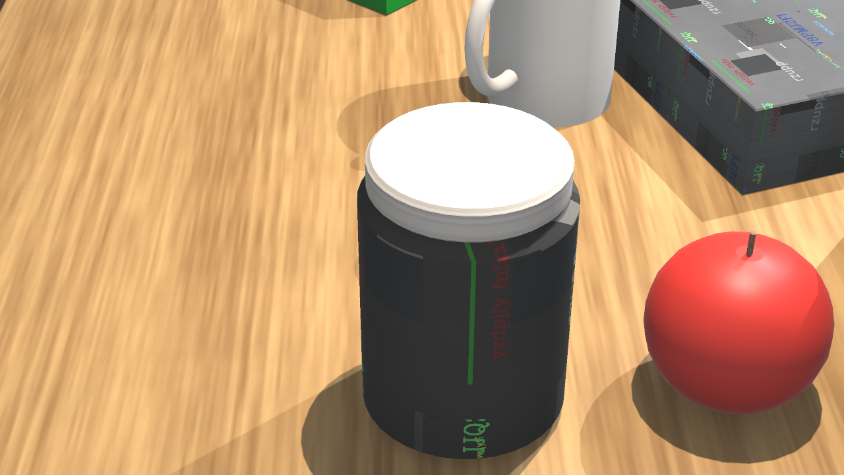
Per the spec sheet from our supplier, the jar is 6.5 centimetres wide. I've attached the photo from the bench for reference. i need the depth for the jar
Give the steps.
True size = 6.5 cm (from the question)
Edge pixels: (359, 280), (573, 280)
Size in the image = 573 − 359 = 214 px
Focal length ≈ 1390 px
Depth = focal length × true size / size in the image = 1390 × 6.5 / 214 = 42.2 cm
